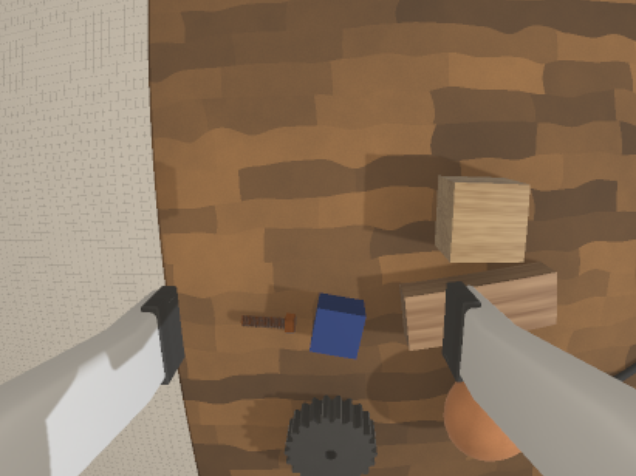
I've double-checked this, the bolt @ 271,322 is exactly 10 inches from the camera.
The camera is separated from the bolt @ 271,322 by 10 inches.
